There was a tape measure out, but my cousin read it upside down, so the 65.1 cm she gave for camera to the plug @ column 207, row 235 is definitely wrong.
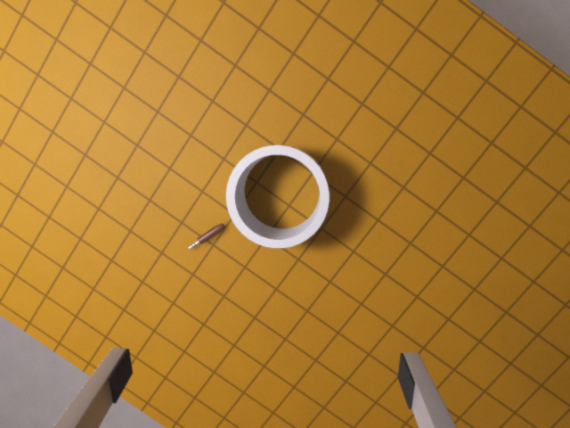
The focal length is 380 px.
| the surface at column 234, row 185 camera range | 33.9 cm. |
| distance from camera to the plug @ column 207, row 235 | 39.1 cm. |
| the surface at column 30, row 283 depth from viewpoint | 42.5 cm. |
